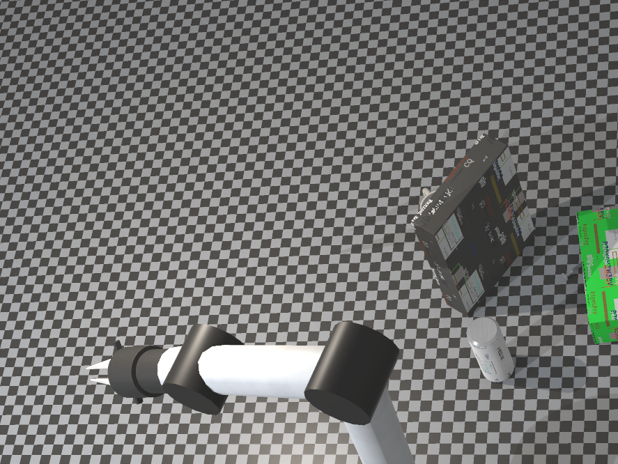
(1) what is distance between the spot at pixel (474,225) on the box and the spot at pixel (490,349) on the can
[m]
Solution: 0.2 meters
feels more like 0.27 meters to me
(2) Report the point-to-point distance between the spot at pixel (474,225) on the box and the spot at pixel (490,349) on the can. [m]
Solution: 0.2 meters
